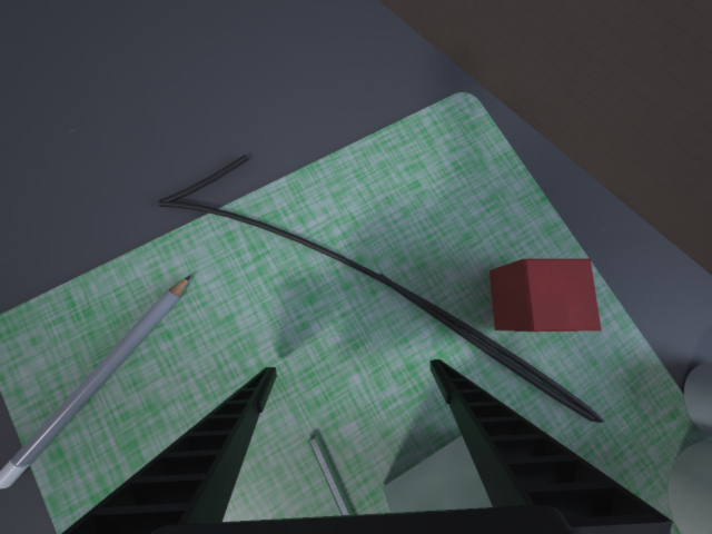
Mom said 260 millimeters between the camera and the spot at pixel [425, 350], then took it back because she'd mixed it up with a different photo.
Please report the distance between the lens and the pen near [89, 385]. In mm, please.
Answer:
about 169 millimeters
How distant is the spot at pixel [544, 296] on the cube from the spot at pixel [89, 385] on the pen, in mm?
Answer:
about 253 millimeters
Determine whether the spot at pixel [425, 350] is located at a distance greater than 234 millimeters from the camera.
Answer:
no
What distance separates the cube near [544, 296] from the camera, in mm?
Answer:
about 165 millimeters
